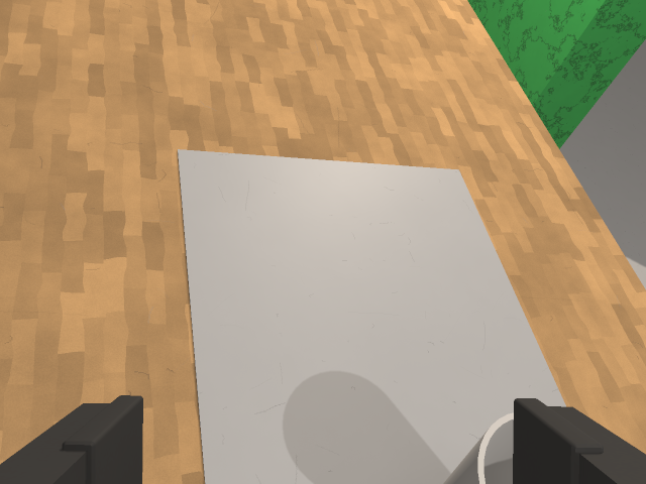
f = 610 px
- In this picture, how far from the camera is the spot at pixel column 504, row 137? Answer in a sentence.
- Seen from the camera, the spot at pixel column 504, row 137 lies at a depth of 631 mm.
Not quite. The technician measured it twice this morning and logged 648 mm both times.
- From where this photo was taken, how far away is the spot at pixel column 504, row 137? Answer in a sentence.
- The spot at pixel column 504, row 137 is at a depth of 648 mm.
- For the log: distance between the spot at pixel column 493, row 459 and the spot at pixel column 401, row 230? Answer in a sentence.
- From the spot at pixel column 493, row 459 to the spot at pixel column 401, row 230 it is 218 mm.
